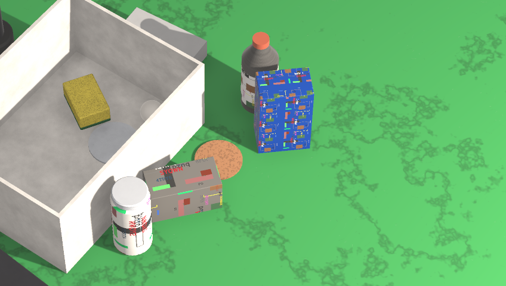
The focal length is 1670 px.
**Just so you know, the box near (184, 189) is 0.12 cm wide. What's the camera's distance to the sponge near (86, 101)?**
About 3.02 m from the camera.

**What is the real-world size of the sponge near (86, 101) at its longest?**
I'd put the sponge near (86, 101) at 0.1 m.

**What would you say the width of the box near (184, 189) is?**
I think there's been a mix-up: it looks like 0.12 m, not 0.12 cm.

